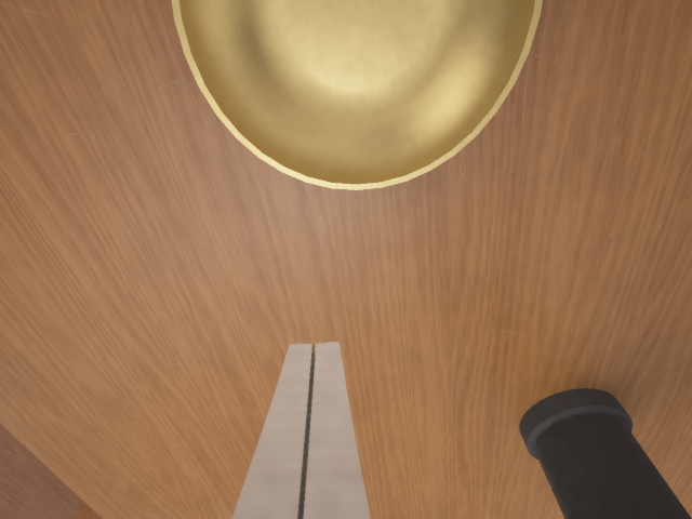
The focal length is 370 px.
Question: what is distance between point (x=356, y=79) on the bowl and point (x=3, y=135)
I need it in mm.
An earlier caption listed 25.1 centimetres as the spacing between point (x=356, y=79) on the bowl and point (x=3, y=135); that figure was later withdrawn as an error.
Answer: 196 millimeters

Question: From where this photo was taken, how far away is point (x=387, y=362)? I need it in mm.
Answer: 303 millimeters

